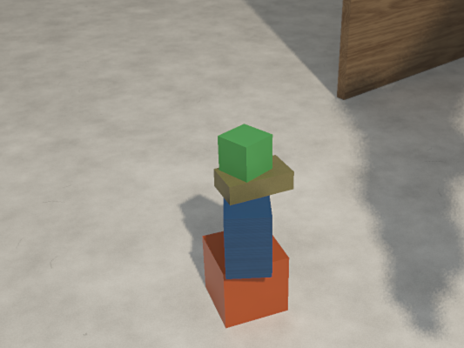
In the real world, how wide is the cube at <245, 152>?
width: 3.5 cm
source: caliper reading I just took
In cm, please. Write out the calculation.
Real size: about 3.5 cm (from the question)
Answer: 3.5 cm
